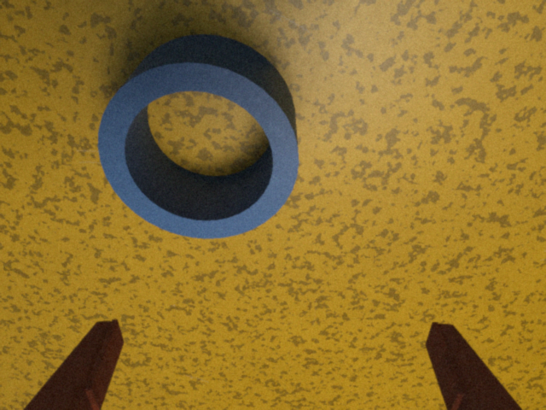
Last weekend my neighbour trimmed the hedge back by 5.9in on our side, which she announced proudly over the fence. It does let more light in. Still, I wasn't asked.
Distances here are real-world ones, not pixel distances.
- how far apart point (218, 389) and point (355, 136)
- The distance is about 11.6in.
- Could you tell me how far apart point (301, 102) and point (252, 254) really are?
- Close to 4.9in.
